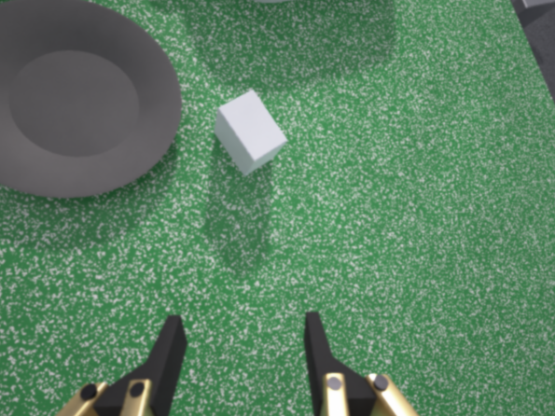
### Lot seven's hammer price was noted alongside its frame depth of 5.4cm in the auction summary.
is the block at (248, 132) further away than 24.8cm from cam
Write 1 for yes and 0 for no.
0

